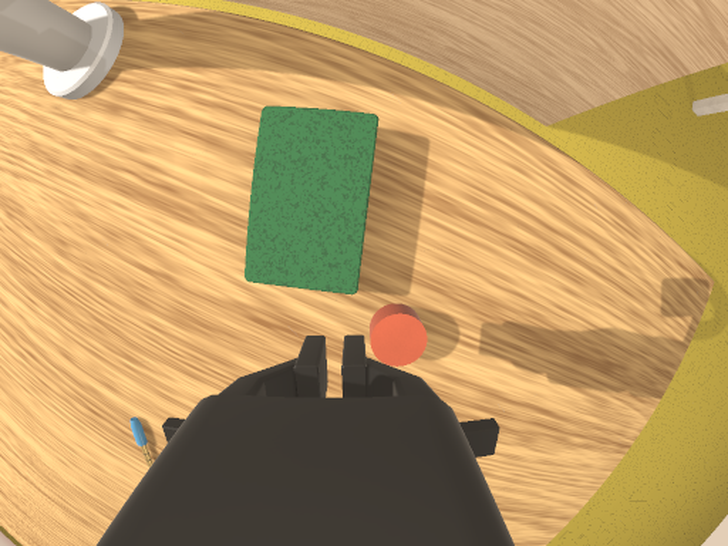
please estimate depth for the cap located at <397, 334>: 210 mm
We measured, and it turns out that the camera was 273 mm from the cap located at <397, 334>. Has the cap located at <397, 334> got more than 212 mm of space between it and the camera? yes
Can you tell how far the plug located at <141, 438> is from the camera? 319 mm
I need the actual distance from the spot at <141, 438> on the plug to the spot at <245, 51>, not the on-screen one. 435 mm
